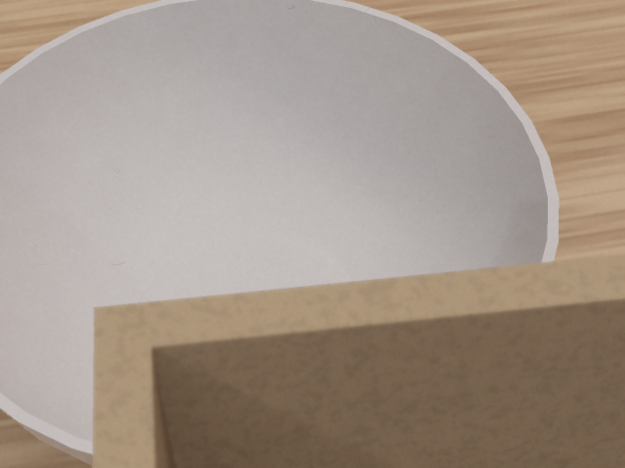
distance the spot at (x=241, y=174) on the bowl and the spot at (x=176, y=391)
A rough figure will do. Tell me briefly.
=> About 23 cm, straight-line.
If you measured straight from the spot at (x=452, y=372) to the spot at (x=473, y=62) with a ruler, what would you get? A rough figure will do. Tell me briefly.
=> Approximately 20 cm.
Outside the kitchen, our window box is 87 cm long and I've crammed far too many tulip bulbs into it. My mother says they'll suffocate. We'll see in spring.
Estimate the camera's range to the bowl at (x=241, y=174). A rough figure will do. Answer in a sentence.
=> It's 40 cm away.
